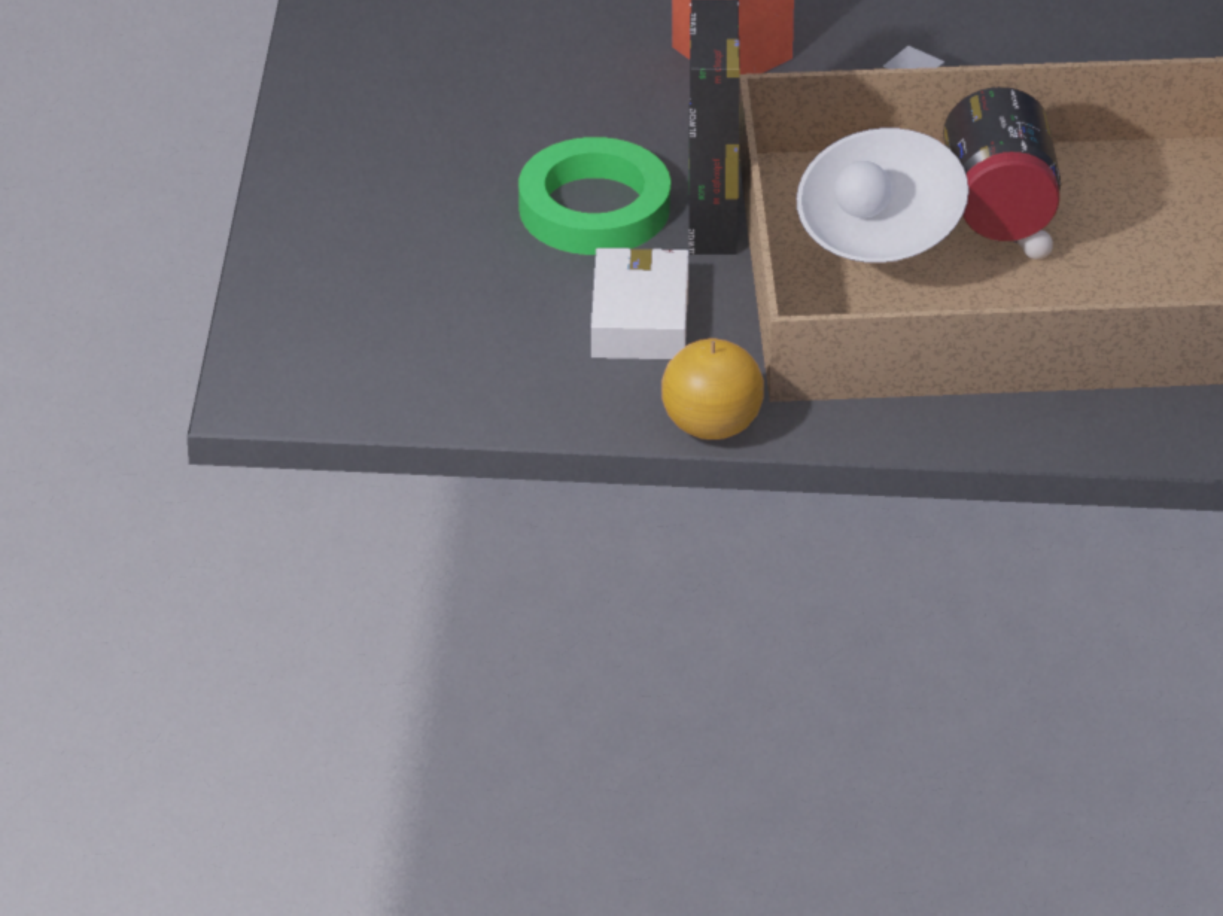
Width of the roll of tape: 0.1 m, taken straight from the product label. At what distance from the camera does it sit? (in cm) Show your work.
True size ≈ 10.0 cm (your figure)
Endpoints: (519, 195), (669, 195)
Size in the image = 669 - 519 = 150 px
Focal length ≈ 5390 px
Depth = focal length × true size / size in the image = 5390 × 10.0 / 150 = 359.3 cm
